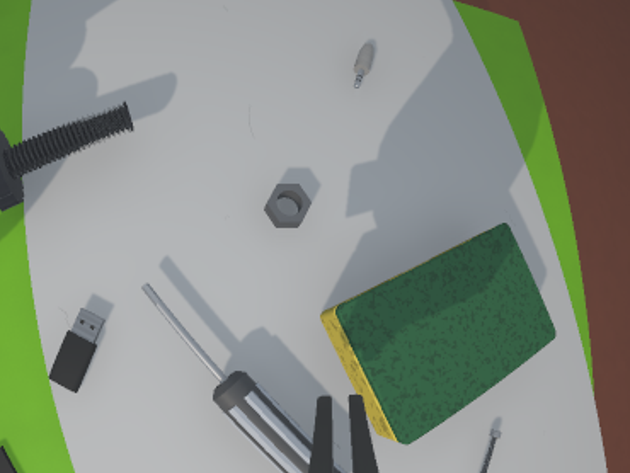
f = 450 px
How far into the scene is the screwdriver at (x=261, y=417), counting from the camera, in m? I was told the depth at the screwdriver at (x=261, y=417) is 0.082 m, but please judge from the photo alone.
Estimated at 0.174 m.
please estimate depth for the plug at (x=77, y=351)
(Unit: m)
About 0.173 m from the camera.
